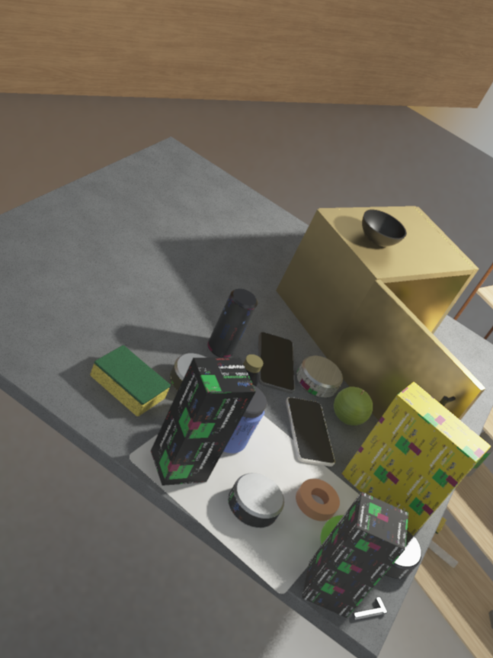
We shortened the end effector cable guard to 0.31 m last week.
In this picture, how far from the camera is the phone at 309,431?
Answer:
That's 1.46 m.
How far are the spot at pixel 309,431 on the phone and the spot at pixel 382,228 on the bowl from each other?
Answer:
My estimate is 0.46 m.
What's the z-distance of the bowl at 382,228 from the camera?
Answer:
Approximately 1.64 m.
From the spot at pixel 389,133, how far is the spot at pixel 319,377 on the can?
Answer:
Roughly 3.87 m in a straight line.
